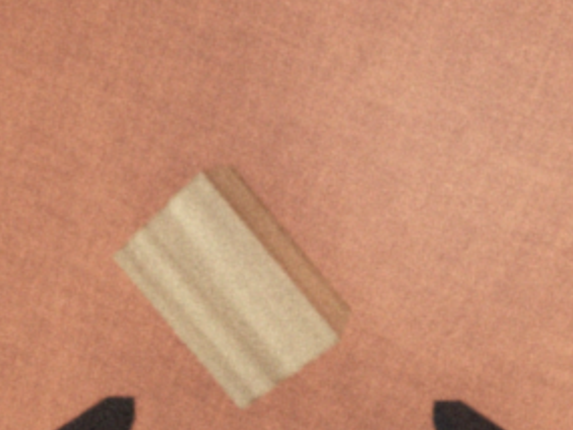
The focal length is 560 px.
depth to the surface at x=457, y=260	154 mm
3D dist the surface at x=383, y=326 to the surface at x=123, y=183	89 mm
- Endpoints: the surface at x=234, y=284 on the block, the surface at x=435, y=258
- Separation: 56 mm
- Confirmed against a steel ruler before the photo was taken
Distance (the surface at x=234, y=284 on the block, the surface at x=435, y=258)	56 mm
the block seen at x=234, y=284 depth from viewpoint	139 mm
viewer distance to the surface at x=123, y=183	171 mm
